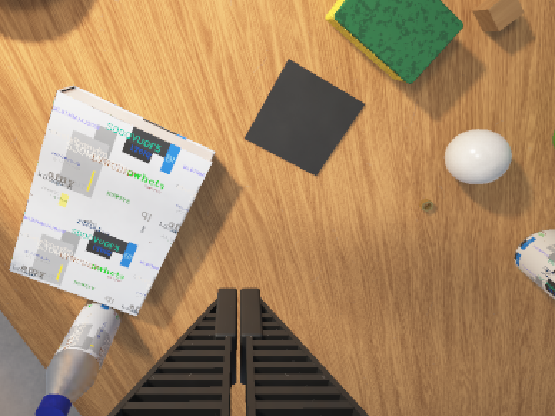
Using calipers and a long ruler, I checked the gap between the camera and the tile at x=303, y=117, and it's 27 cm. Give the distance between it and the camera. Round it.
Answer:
27 cm
